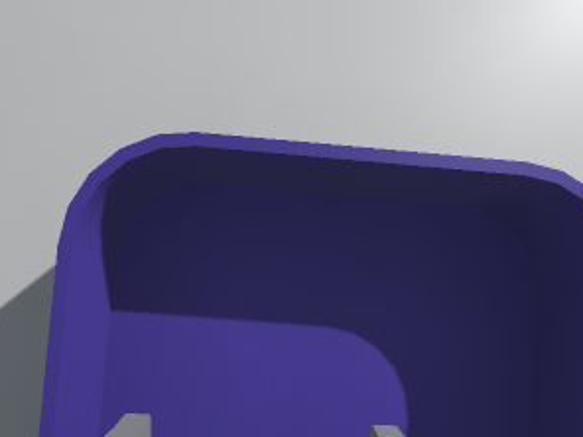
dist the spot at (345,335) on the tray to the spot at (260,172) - 55 millimeters
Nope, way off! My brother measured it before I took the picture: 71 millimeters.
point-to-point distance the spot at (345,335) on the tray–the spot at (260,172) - 71 millimeters
